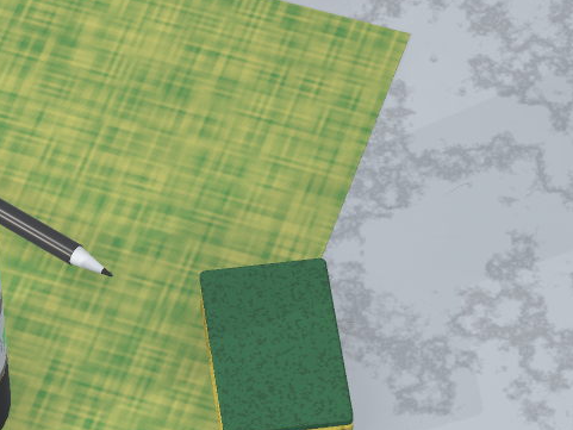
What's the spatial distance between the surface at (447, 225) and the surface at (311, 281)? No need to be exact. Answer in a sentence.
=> I'd say 0.1 m.
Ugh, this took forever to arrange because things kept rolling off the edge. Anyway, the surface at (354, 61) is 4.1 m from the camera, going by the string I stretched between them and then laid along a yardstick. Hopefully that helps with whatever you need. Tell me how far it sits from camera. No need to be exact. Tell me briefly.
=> 4.1 m.
